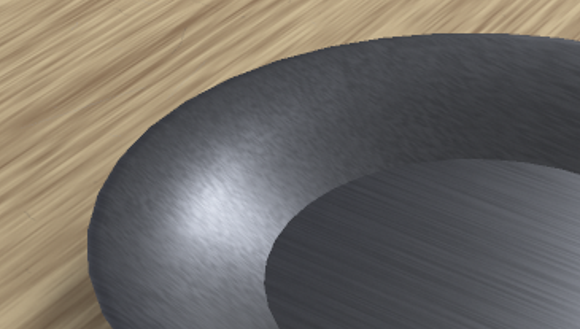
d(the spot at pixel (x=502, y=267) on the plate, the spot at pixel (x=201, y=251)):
3 in
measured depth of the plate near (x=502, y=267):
13 in
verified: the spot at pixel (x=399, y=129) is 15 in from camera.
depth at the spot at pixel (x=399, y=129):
15 in
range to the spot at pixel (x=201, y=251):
13 in
